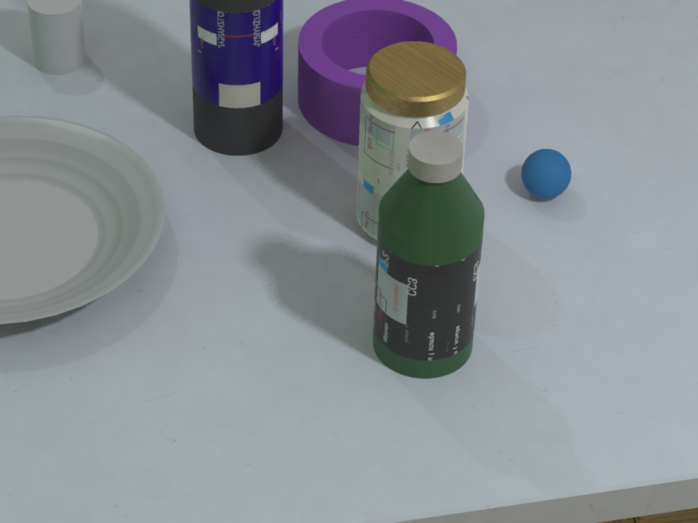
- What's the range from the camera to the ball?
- 128.5 centimetres
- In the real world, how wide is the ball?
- 3.2 centimetres
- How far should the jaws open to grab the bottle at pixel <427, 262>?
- 5.9 centimetres
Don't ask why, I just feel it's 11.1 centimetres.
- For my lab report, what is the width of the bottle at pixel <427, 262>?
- 5.9 centimetres
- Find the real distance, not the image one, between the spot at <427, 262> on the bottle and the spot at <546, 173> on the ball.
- 19.2 centimetres
